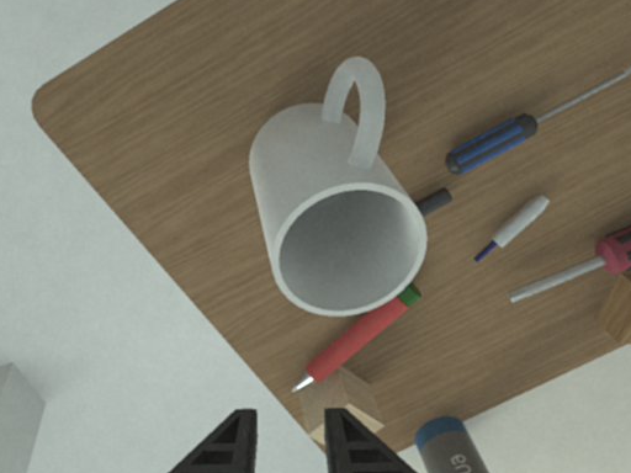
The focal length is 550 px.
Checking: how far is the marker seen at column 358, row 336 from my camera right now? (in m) approximately 0.372 m
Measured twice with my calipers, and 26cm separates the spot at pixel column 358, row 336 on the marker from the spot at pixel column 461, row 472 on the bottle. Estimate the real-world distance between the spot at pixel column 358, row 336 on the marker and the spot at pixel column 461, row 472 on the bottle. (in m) 0.26 m
